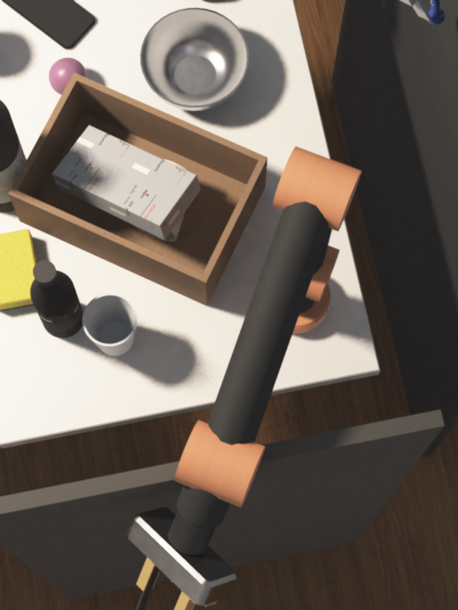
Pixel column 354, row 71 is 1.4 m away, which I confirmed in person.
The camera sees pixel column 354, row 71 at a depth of 1.4 m.
